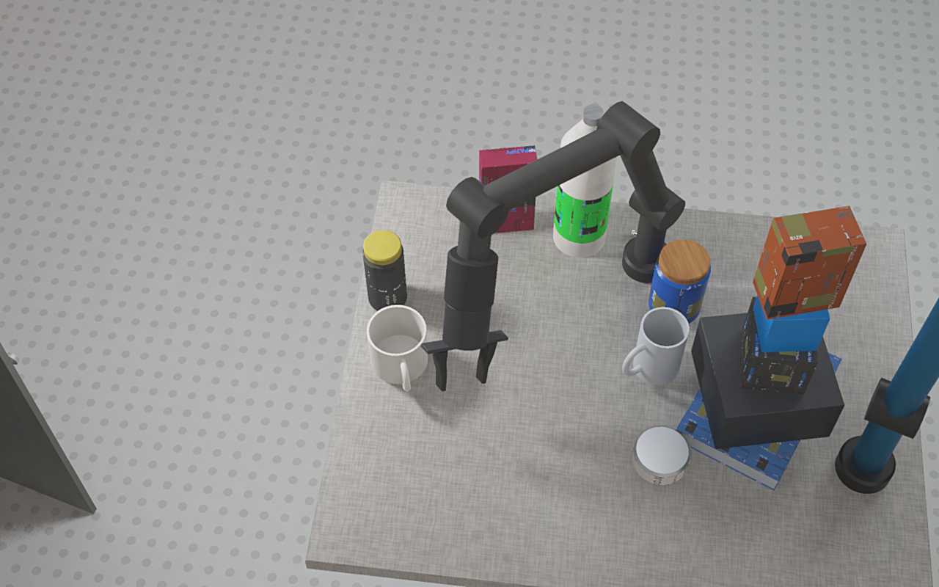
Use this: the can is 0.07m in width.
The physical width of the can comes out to 0.07m.
